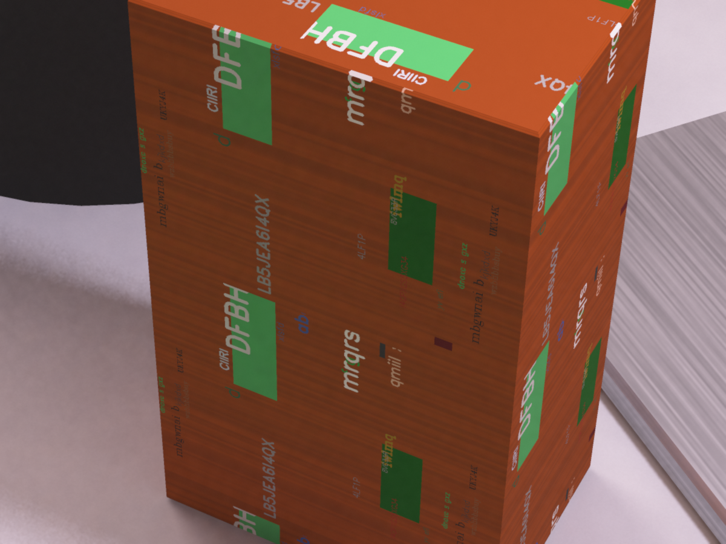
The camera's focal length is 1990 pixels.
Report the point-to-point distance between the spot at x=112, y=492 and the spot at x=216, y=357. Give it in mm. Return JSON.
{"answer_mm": 74}
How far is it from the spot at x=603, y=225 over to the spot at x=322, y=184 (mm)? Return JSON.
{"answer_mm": 77}
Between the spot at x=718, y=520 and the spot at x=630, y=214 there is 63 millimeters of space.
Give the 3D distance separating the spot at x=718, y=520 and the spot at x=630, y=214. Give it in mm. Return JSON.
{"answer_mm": 63}
